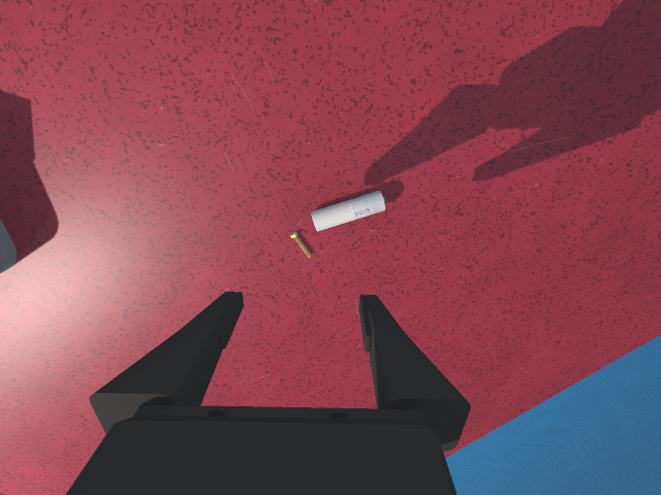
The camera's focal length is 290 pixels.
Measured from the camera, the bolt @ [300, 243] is 21.7 centimeters away.
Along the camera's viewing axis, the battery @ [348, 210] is 19.8 centimeters out.
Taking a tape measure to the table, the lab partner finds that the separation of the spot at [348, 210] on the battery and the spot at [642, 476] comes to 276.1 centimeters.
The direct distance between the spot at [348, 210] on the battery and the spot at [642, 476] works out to 276.1 centimeters.
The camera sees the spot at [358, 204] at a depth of 19.7 centimeters.
